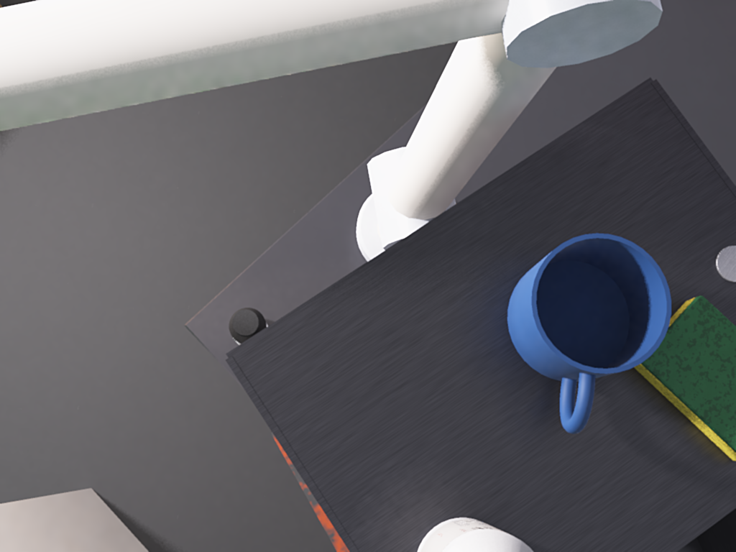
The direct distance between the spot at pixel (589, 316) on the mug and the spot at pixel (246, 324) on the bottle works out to 0.529 m.
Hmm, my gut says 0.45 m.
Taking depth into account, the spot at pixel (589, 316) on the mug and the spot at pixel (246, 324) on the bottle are 0.529 m apart.
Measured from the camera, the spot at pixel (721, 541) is 1.115 m away.
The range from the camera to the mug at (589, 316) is 0.672 m.
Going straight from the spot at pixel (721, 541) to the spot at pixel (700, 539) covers 0.067 m.
